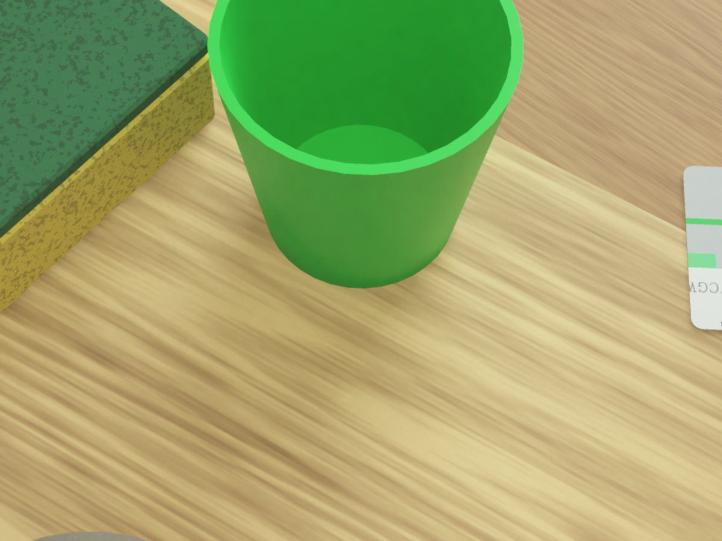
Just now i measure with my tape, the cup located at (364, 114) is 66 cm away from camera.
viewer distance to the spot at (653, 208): 66 cm.
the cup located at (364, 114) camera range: 66 cm.
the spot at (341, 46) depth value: 63 cm.
